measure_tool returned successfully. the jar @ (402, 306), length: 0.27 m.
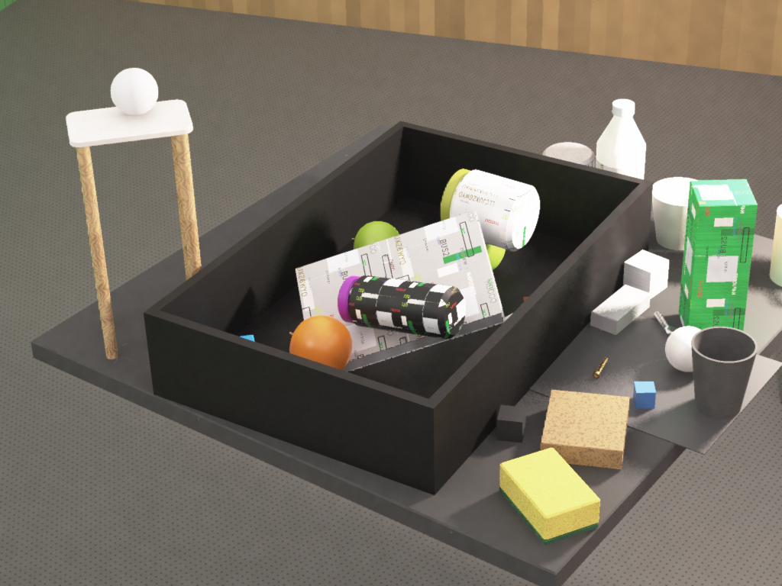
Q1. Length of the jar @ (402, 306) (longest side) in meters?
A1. 0.27 m.

